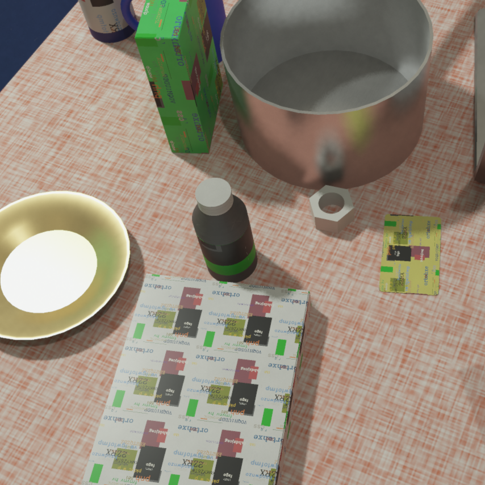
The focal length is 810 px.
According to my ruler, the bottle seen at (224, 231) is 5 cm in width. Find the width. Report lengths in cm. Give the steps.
Actual size = 5.0 cm, as given
So the width is 5.0 cm.
